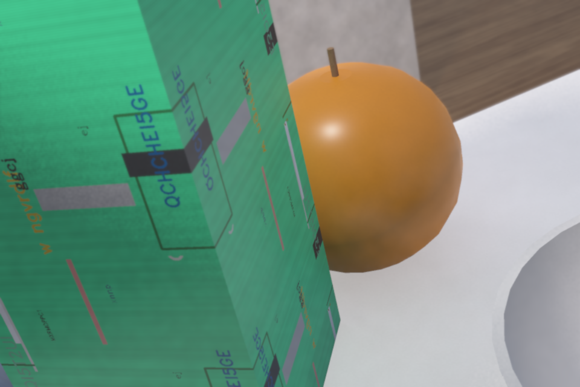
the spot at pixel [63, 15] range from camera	14.2 cm
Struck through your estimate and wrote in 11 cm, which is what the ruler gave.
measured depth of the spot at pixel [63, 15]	11 cm
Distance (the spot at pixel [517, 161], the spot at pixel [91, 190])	17.2 cm
